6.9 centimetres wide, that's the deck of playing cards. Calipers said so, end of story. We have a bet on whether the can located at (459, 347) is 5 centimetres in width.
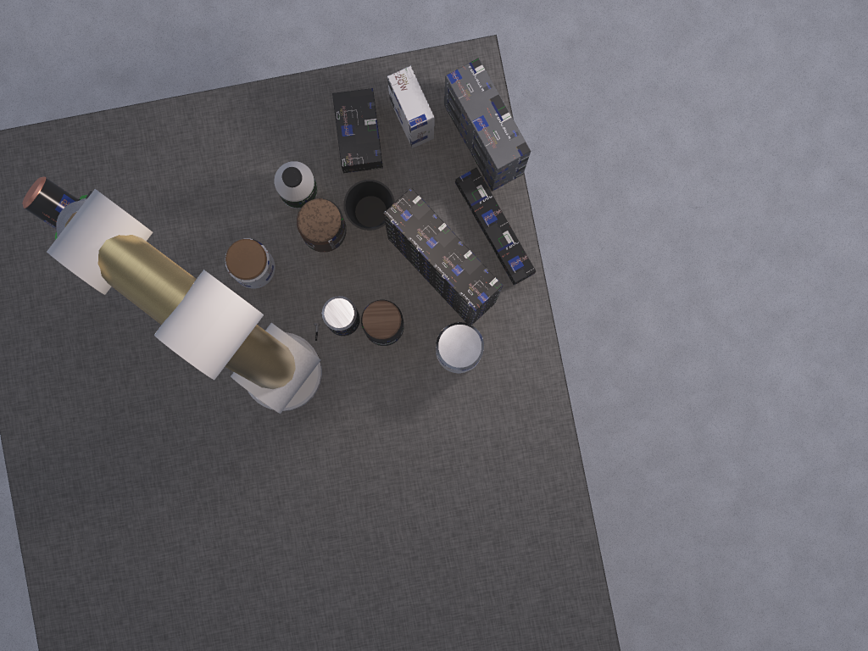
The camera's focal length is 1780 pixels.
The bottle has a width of 6 centimetres.
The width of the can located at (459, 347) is 7 centimetres.
